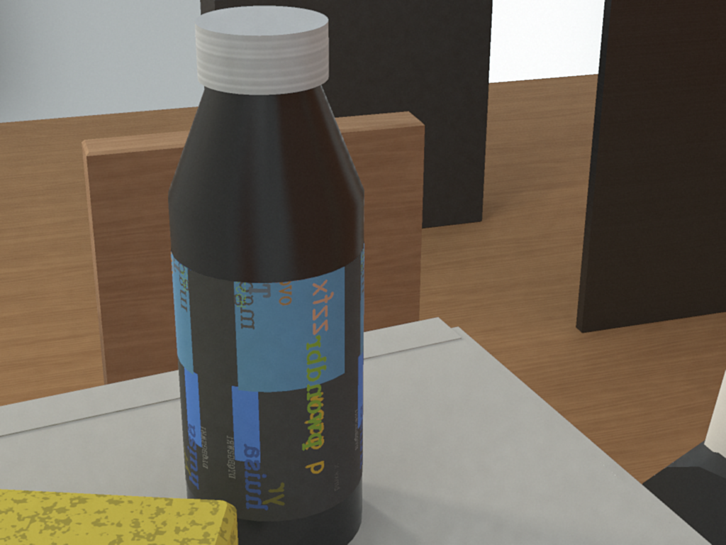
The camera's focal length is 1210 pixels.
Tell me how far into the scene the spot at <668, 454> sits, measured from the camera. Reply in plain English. It's about 2575 millimeters away.
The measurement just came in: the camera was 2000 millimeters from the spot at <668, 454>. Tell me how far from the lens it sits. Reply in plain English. 2000 millimeters, as you mentioned.
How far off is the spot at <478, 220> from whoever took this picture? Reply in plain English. The depth is 2923 millimeters.
